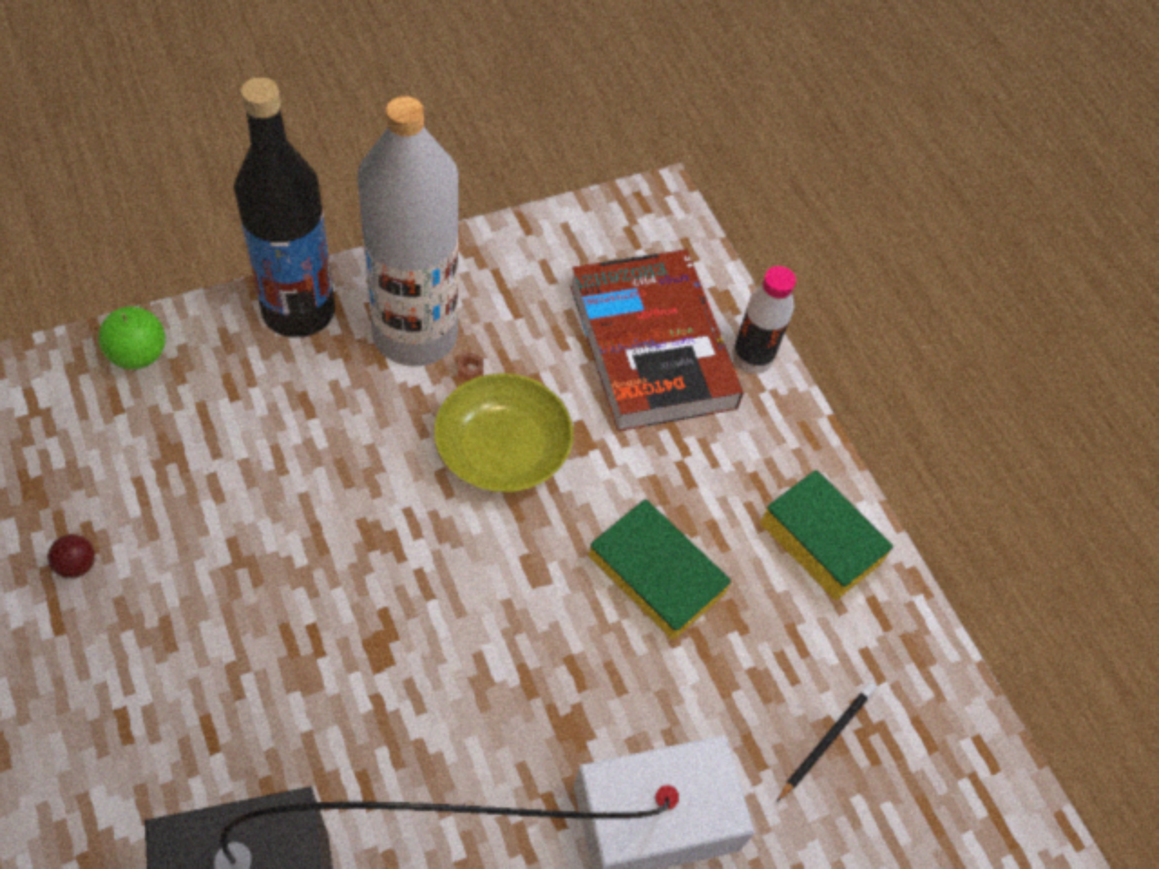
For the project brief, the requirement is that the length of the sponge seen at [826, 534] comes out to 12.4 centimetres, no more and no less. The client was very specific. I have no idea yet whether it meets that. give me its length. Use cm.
10.7 centimetres
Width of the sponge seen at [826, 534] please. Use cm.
7.6 centimetres
